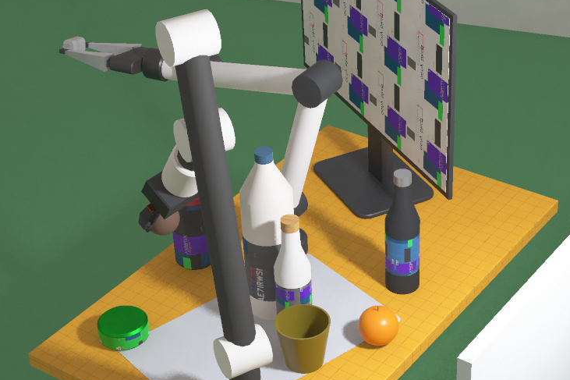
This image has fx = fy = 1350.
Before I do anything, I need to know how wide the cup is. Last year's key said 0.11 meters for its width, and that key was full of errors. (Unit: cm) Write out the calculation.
Distance ≈ 214.0 cm
Opposite edges: (278, 339), (327, 339)
Size in pixels = 327 − 278 = 49 px
True size = distance × size in pixels ÷ focal length = 214.0 × 49 ÷ 1350 = 7.8 cm
